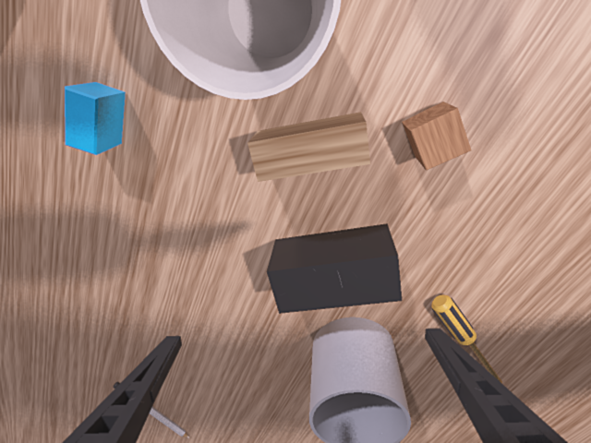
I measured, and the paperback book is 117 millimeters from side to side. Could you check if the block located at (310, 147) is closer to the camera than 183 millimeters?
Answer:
no
